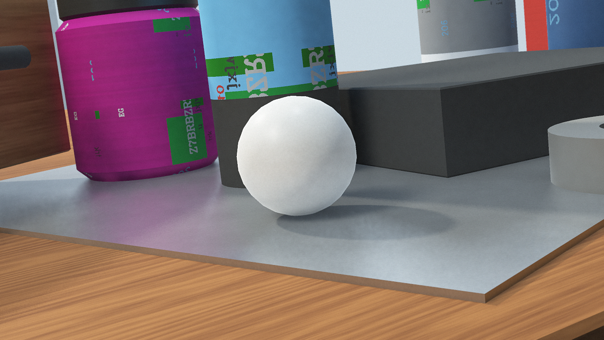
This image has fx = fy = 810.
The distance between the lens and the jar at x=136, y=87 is 41 centimetres.
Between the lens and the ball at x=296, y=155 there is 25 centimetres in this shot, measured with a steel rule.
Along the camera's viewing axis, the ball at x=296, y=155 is 25 centimetres out.
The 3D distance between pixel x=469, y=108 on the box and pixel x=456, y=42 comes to 27 centimetres.
